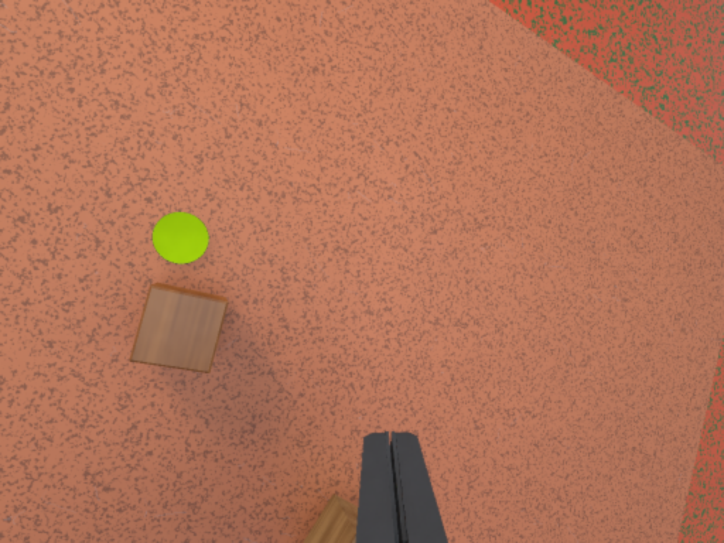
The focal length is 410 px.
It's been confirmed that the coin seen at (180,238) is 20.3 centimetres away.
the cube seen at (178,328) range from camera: 17.5 centimetres.
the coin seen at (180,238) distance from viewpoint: 20.3 centimetres.
